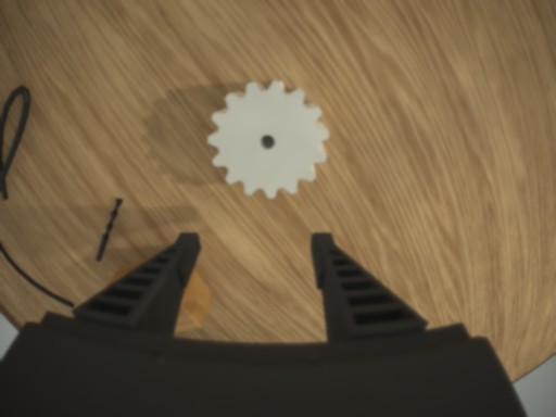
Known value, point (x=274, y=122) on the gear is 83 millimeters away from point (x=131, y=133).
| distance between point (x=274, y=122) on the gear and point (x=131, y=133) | 83 millimeters |
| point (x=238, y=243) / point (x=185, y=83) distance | 94 millimeters |
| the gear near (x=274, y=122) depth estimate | 102 millimeters |
